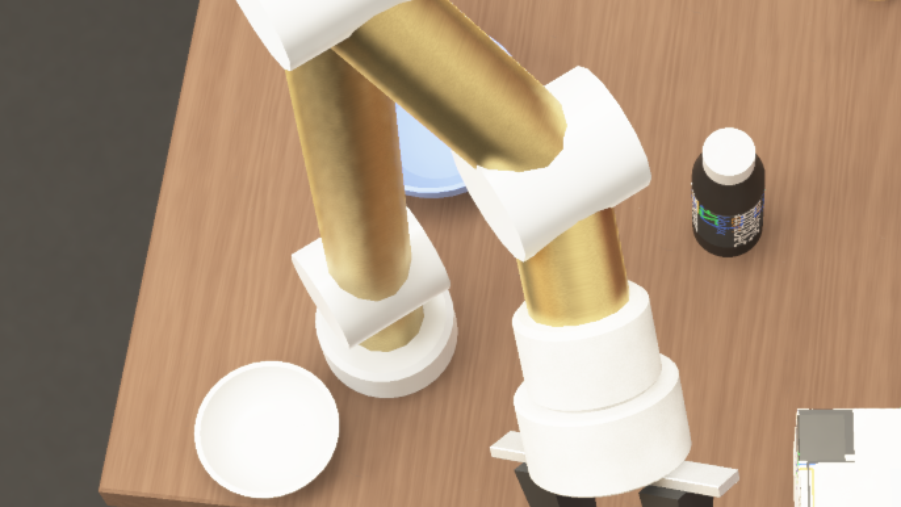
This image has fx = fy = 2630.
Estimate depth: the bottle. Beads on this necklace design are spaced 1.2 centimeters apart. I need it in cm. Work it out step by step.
Actual size ~ 4.1 cm
Opposite edges: (692, 193), (763, 193)
Apparent size = 763 - 692 = 71 px
Distance = focal length * actual size / apparent size = 2630 * 4.1 / 71 = 151.9 cm
